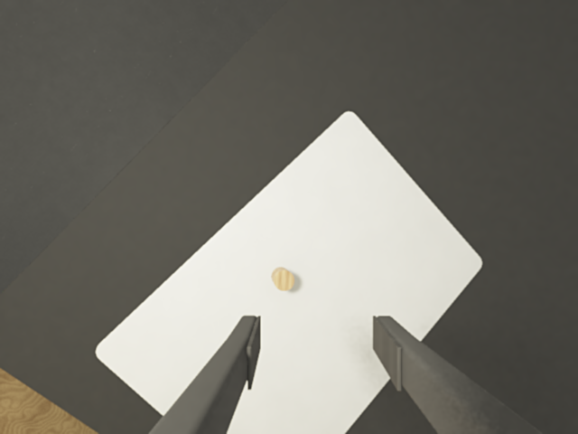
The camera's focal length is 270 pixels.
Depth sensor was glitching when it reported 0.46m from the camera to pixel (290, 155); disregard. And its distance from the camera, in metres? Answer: 0.423m
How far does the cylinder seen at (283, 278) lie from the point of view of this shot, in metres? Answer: 0.376m
